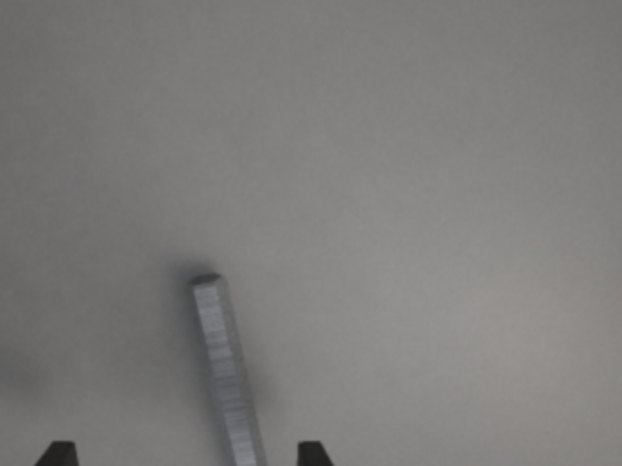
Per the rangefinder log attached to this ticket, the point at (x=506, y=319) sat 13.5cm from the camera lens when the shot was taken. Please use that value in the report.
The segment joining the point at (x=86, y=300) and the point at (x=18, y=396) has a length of 3.6cm.
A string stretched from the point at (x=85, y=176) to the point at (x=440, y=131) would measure 8.3cm.
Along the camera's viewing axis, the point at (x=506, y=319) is 13.5cm out.
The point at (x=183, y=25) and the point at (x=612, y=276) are 13.3cm apart.
